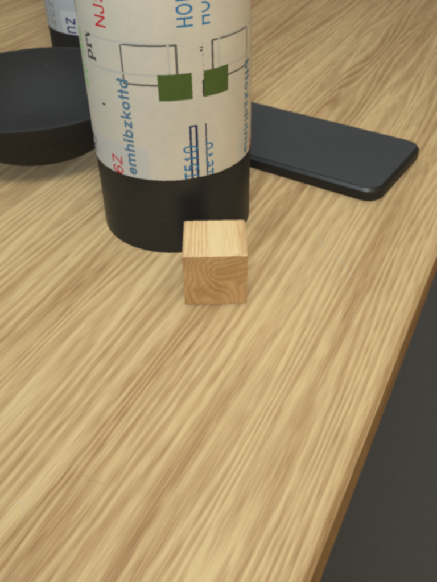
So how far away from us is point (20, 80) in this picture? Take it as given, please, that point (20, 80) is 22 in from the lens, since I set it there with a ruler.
22 in
